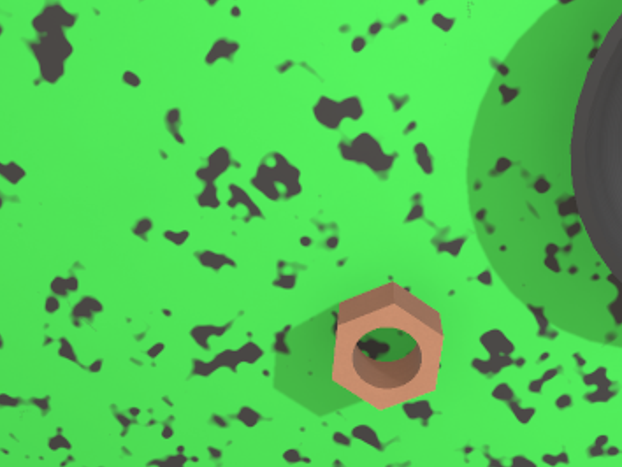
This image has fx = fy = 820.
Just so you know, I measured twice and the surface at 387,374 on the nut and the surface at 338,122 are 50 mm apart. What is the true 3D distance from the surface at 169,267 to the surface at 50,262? 23 mm
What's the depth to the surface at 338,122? 148 mm
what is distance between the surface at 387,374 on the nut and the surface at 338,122 50 mm
